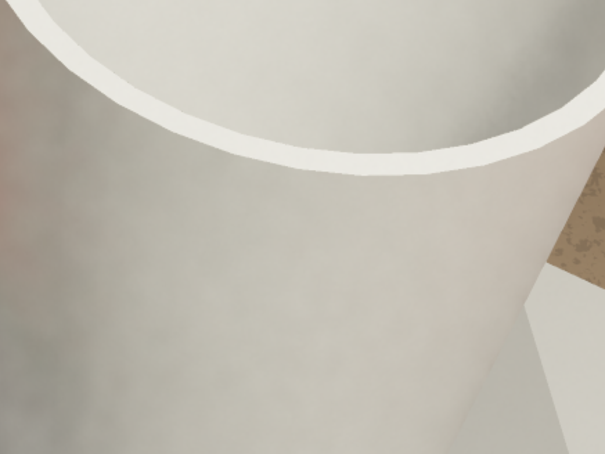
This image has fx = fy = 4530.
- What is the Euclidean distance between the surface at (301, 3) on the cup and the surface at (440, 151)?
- The distance is about 0.071 m.
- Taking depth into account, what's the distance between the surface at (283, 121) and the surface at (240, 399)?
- Around 0.059 m, point to point.
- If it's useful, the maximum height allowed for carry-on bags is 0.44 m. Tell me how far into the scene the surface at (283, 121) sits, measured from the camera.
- Close to 0.525 m.
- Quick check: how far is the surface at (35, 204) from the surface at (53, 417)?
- Somewhere around 0.033 m.
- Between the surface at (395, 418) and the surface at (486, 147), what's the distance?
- 0.046 m or so.
